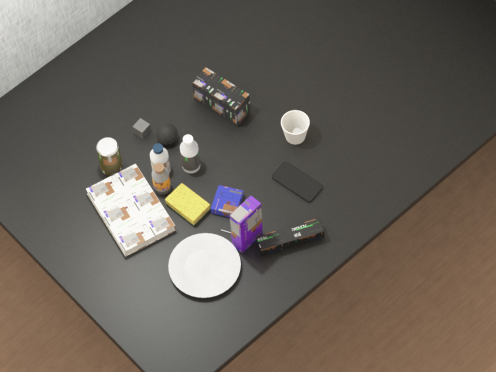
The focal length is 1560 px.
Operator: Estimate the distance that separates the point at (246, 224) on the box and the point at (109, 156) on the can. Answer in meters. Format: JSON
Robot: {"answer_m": 0.47}
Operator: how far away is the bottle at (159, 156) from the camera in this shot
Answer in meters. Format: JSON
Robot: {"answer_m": 4.57}
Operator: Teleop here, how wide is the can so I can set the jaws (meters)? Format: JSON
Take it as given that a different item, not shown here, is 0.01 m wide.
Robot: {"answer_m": 0.07}
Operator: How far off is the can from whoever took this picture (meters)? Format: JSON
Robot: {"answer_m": 4.57}
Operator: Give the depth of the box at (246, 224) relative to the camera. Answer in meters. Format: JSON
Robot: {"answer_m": 4.41}
